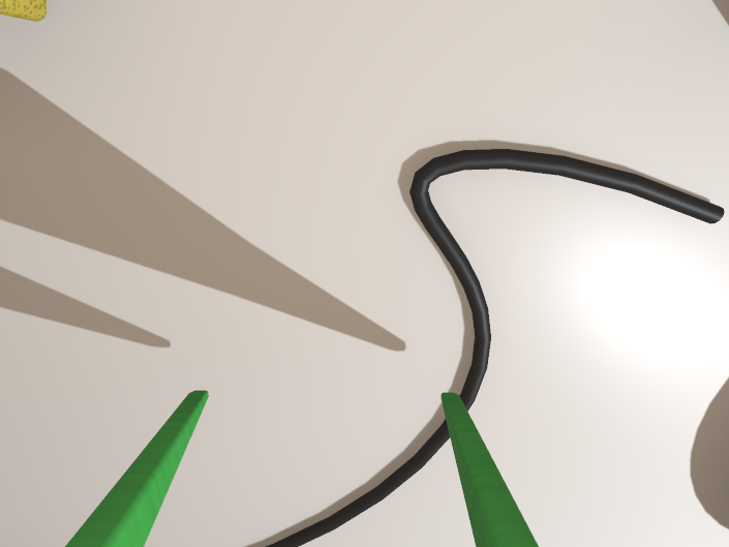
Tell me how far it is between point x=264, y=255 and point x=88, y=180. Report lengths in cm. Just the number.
5.9

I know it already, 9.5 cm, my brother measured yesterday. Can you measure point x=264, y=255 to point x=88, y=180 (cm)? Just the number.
9.5

